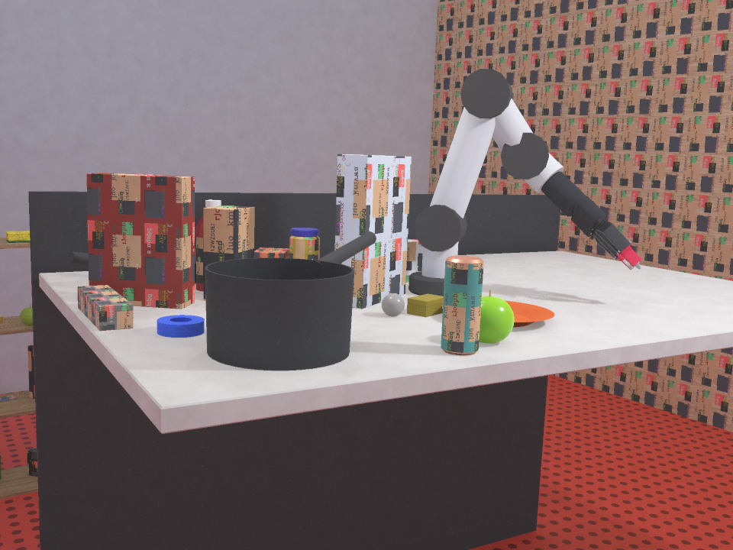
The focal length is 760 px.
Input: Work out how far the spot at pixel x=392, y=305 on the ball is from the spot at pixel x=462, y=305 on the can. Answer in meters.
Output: Just about 0.249 meters.
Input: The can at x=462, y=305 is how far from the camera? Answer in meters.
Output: Somewhere near 1.045 meters.
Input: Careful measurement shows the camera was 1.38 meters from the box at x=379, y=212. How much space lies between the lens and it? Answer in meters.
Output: That's given as 1.38 meters.
